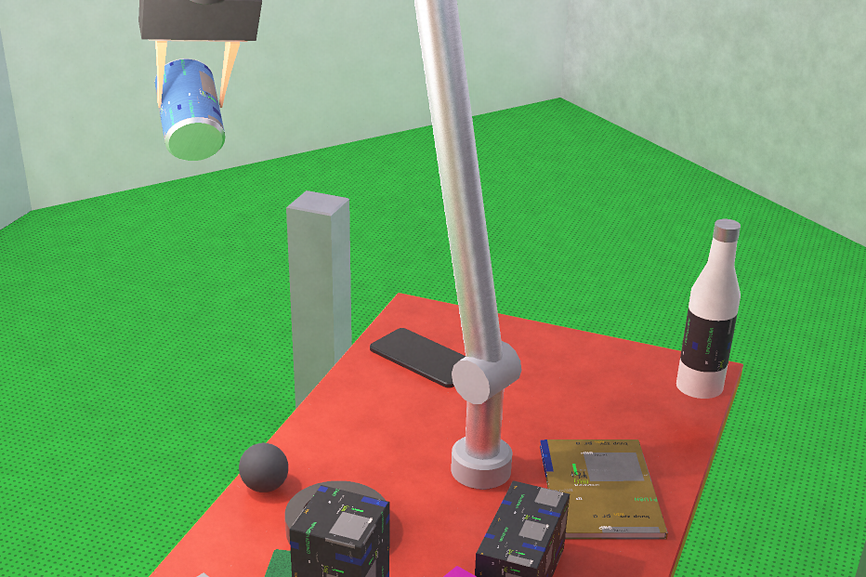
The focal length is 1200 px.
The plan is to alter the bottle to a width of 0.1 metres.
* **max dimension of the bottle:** 0.24 metres
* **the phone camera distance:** 1.62 metres
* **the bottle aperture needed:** 0.06 metres
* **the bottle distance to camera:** 1.48 metres
